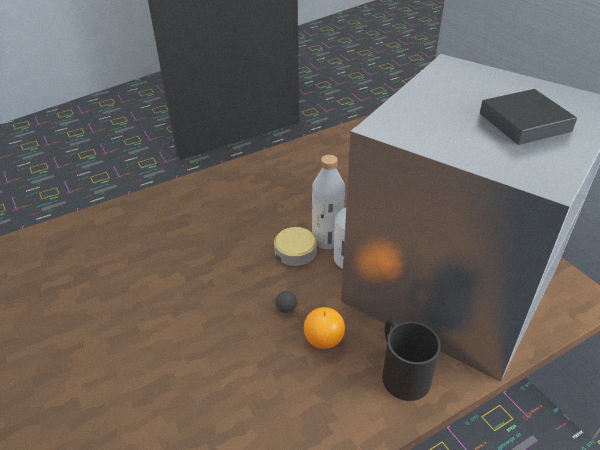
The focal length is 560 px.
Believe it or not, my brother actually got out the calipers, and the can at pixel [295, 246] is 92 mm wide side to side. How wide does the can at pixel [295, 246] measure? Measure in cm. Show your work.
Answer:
Actual size = 9.2 cm, as given
There's nothing to calculate: the width is 9.2 cm.
